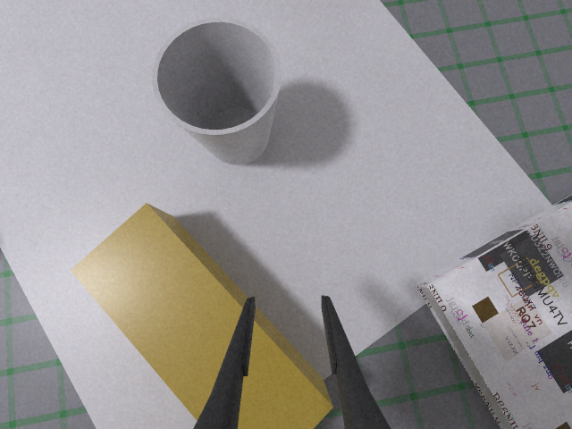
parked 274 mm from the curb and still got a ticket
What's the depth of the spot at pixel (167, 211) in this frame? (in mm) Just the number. 249
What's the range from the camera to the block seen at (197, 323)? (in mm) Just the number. 188
